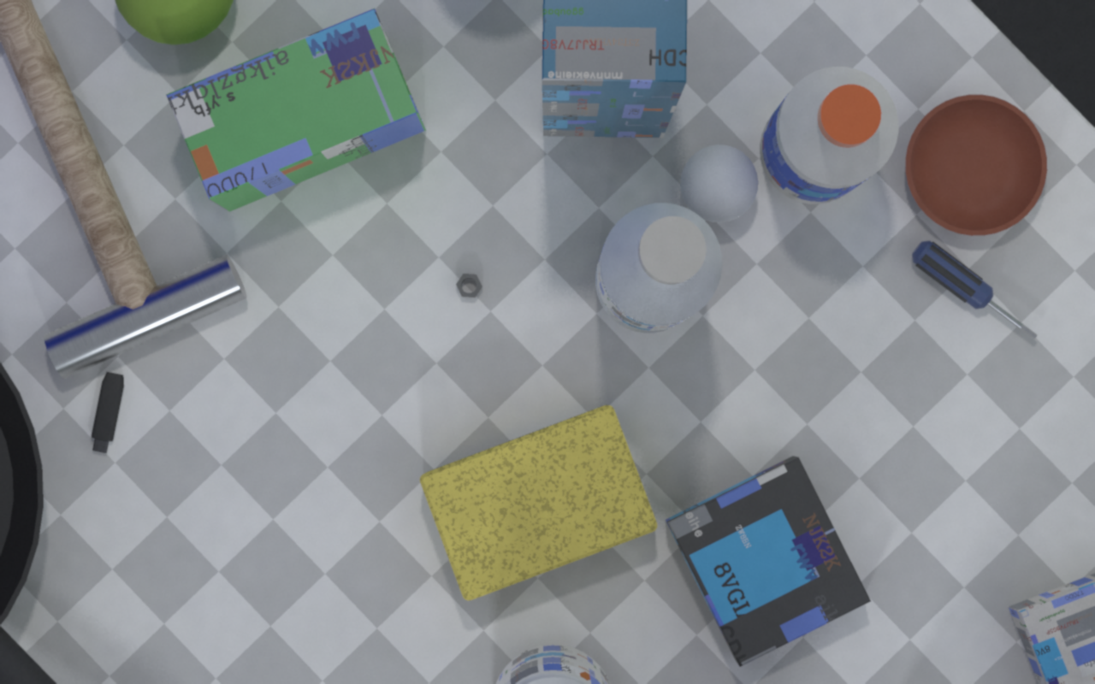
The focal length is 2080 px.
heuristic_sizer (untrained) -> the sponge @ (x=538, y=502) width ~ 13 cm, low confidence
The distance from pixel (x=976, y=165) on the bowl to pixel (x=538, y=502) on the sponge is 31 cm.
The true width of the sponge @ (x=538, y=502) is 7 cm.
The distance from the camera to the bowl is 116 cm.
